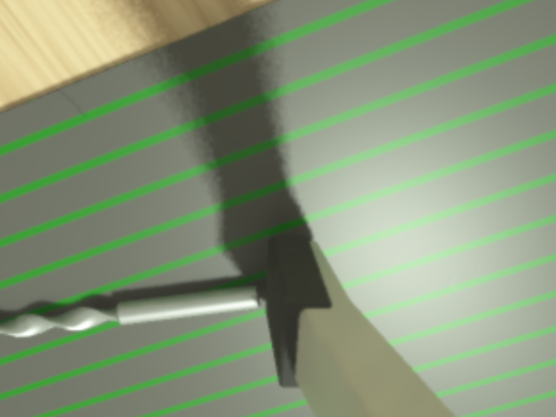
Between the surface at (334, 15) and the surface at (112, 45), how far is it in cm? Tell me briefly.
I get 3.9 cm.

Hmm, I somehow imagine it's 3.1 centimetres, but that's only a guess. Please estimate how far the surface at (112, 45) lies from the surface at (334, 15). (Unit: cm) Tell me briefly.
roughly 3.9 cm

